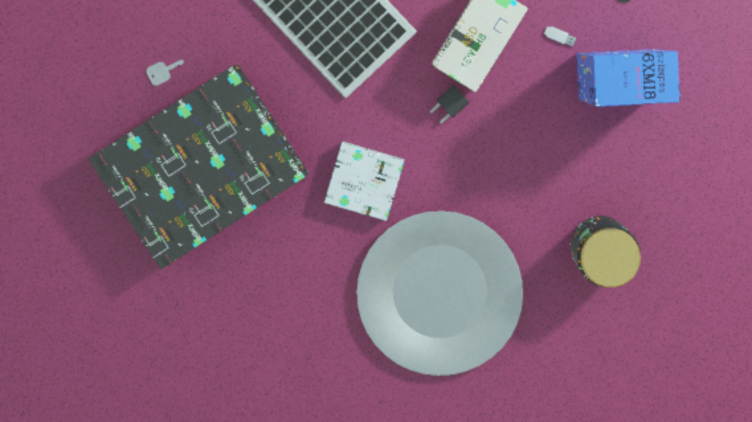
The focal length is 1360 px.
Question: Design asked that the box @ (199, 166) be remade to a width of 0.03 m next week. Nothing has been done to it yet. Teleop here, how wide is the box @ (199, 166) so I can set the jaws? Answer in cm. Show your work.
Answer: Distance ≈ 176.1 cm
Edges: (125, 214), (273, 118)
Apparent size = √((273 - 125)² + (214 - 118)²) = 176 px
Real size = distance × apparent size / focal length = 176.1 × 176 / 1360 = 22.8 cm
